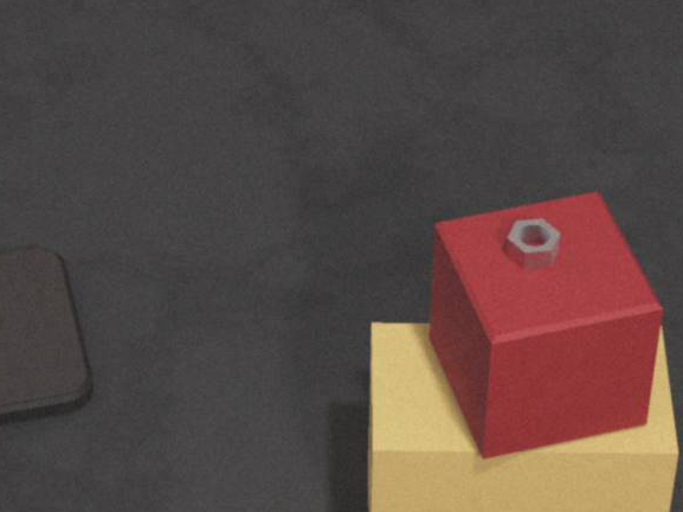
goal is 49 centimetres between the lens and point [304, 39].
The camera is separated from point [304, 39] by 92 centimetres.
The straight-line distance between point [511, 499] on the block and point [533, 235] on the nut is 8 centimetres.
